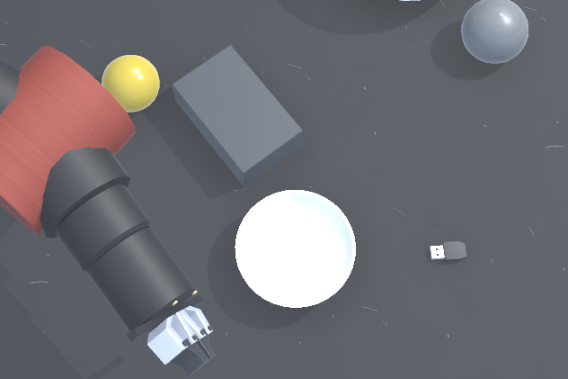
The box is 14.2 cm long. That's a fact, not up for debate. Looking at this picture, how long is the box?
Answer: 14.2 cm
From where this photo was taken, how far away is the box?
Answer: 108.6 cm
